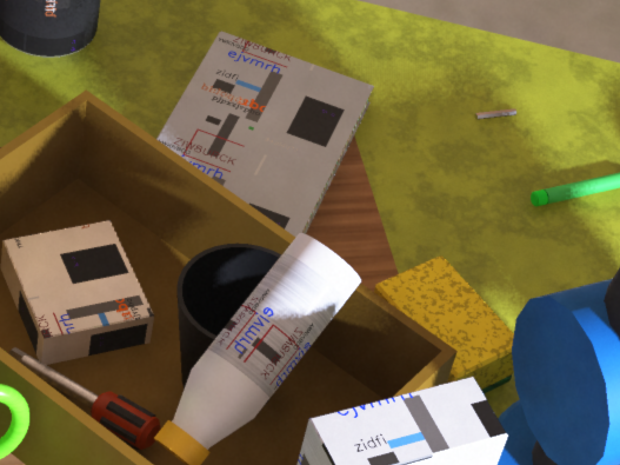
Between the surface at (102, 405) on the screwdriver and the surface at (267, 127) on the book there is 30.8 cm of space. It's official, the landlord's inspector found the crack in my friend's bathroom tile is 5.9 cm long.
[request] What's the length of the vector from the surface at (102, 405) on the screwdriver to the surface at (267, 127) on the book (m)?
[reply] 0.308 meters
